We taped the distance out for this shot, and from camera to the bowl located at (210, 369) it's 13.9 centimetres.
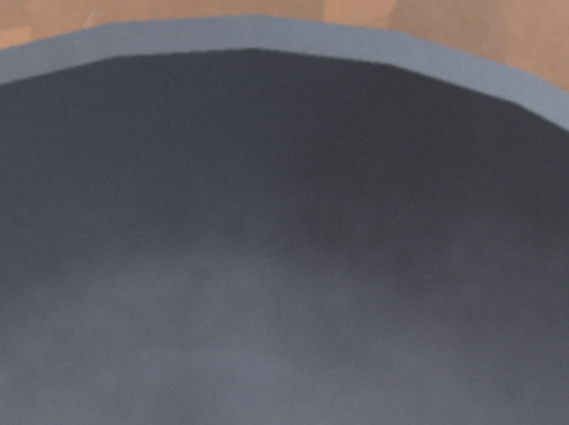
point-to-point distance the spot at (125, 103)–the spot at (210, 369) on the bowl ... 4.8 centimetres
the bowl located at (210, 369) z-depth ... 13.9 centimetres
